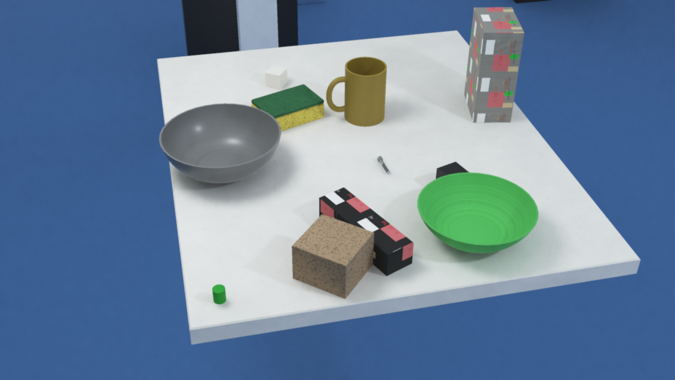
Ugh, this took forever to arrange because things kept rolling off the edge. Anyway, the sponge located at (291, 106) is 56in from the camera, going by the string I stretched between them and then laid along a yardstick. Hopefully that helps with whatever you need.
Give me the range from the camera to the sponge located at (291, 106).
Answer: 56in.
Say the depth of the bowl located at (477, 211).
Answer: Approx. 48.7in.
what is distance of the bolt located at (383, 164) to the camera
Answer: Approx. 52.5in.
